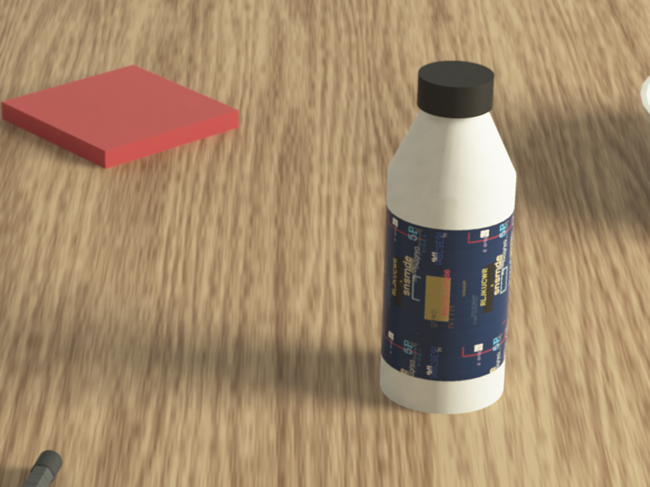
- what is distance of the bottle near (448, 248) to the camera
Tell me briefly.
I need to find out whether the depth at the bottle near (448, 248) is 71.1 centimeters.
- 95.4 centimeters.
